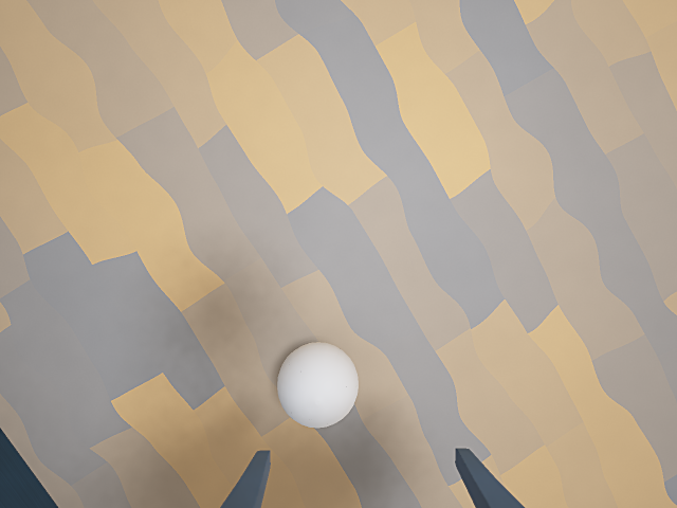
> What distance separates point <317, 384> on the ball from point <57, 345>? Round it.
approx. 6 inches
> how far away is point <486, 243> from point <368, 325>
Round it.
approx. 3 inches
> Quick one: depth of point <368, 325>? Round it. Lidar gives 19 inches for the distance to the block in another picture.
approx. 8 inches
